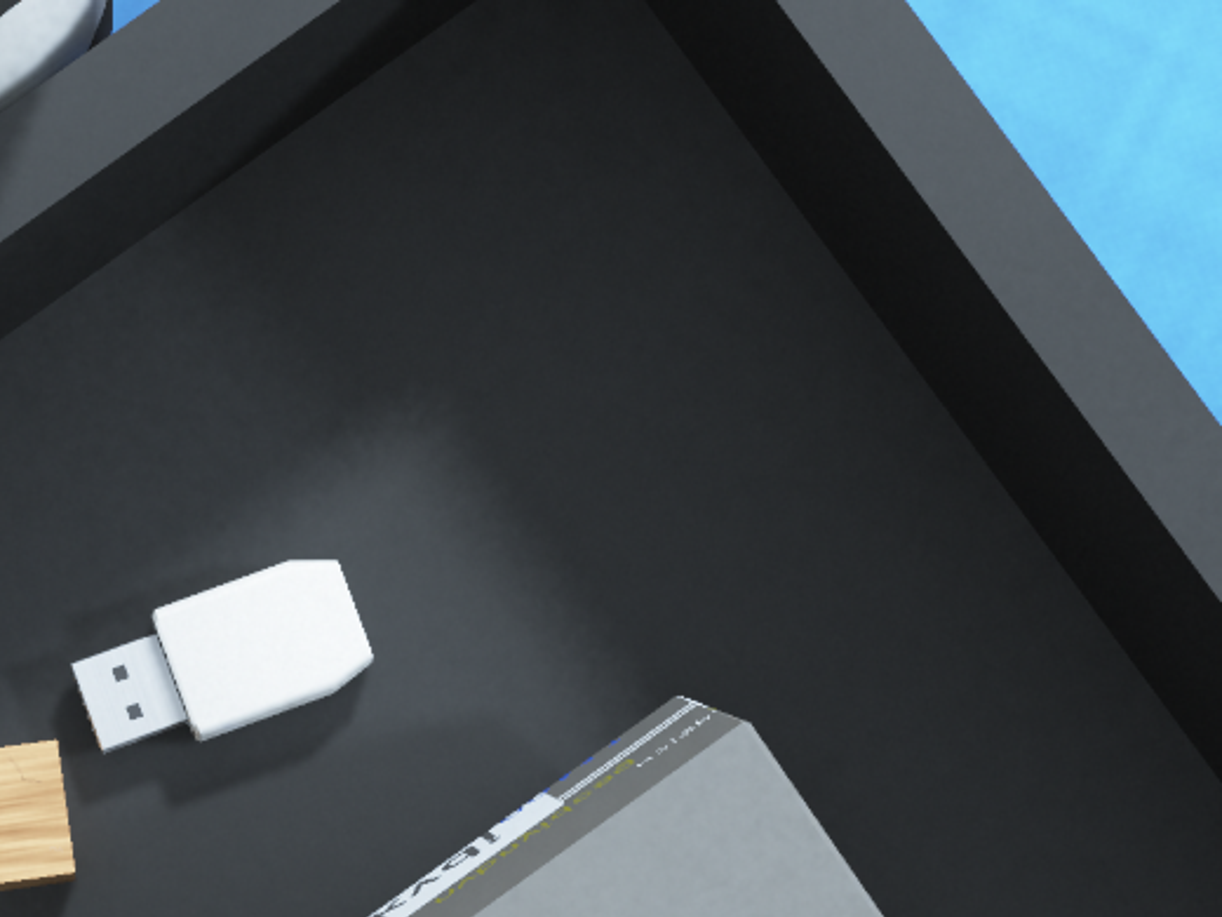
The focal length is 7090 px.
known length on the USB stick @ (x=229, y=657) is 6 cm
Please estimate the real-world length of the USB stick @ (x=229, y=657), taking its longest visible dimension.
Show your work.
Real span: about 6.0 cm (from the question)
No estimate is needed, so the answer is 6.0 cm.
